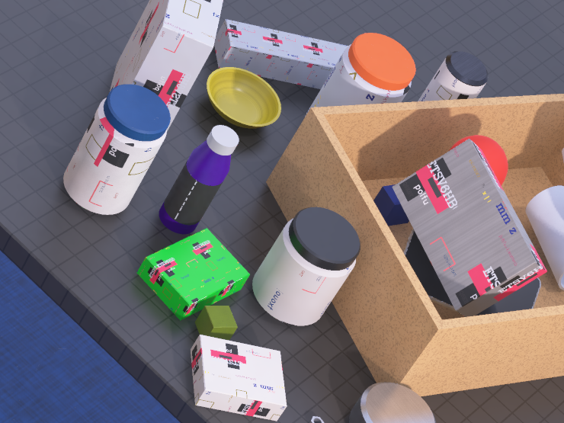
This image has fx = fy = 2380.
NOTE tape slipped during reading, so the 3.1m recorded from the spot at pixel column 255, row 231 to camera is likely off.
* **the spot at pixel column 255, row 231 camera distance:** 2.5m
